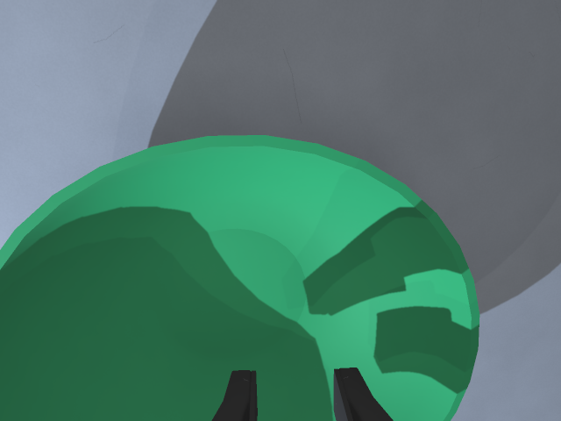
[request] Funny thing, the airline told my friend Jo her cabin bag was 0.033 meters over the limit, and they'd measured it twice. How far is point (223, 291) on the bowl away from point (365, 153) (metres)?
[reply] 0.087
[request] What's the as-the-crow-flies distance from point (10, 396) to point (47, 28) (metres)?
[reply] 0.129
